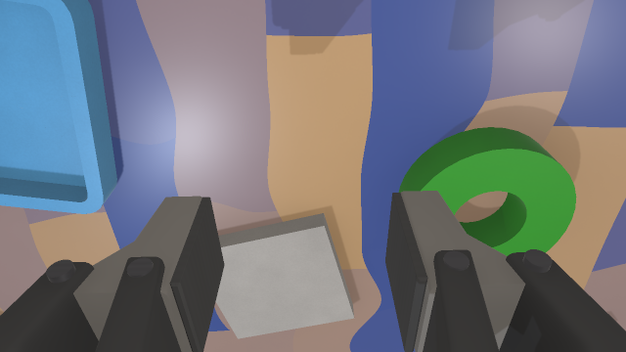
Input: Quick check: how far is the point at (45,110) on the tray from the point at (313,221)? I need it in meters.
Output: 0.122 metres.
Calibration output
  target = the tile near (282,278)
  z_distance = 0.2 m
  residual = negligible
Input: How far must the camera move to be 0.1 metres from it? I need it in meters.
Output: 0.1 metres.
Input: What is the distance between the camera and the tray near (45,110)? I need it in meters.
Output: 0.157 metres.
